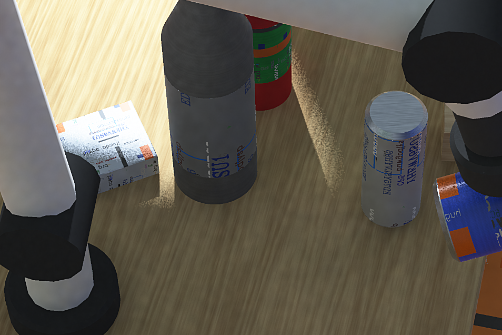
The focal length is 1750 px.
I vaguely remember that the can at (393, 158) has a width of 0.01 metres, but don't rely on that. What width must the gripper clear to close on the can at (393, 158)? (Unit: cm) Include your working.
Depth ~ 149.2 cm
Endpoints: (362, 157), (423, 160)
Span in the image = sqrt((423 - 362)**2 + (160 - 157)**2) = 61 px
Physical span = depth * span in the image / focal length = 149.2 * 61 / 1750 = 5.2 cm
